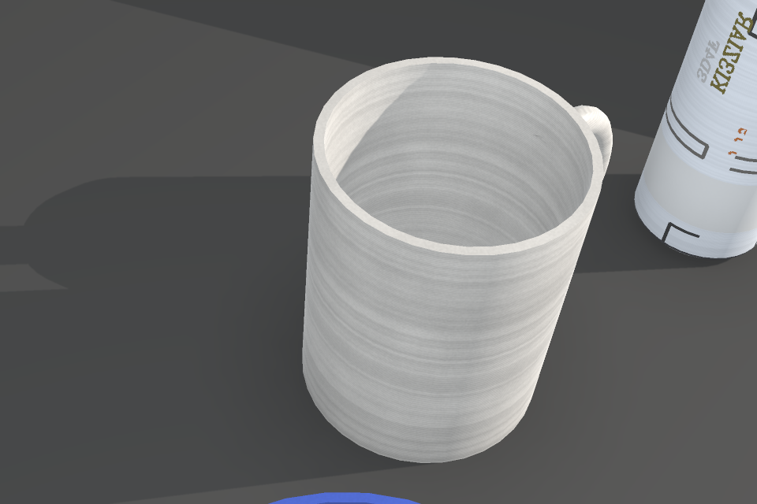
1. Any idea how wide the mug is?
79 mm or so.
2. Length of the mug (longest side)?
Somewhere around 130 mm.
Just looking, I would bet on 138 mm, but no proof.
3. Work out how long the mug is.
My estimate is 130 mm.
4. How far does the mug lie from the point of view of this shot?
Estimated at 293 mm.
